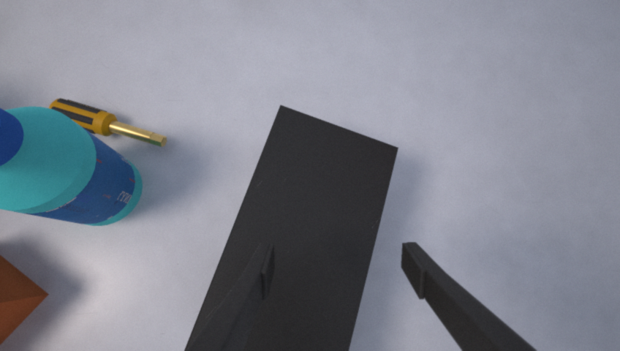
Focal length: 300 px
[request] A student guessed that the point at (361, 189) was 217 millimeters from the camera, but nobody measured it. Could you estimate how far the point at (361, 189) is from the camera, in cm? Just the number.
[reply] 18.9
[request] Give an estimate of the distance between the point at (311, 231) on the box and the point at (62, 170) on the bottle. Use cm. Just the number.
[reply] 13.4
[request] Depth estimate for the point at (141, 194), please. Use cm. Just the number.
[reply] 24.2
